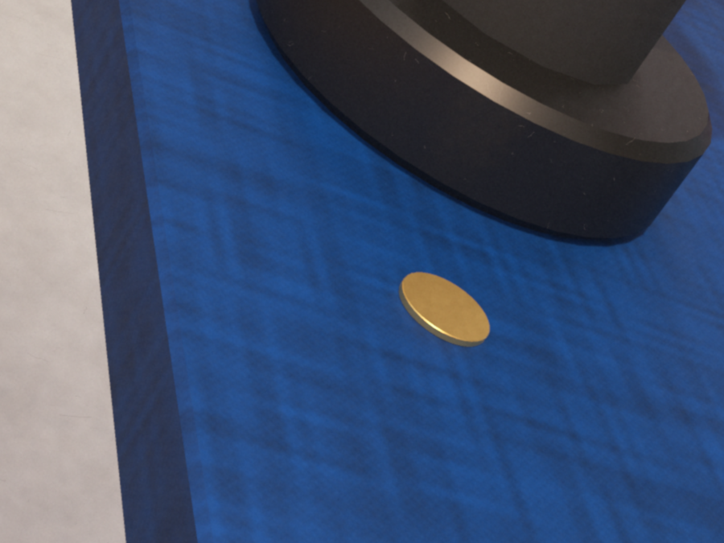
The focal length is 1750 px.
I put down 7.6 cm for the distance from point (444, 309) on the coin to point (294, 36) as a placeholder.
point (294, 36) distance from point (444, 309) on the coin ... 10 cm
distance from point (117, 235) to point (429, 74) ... 9.6 cm
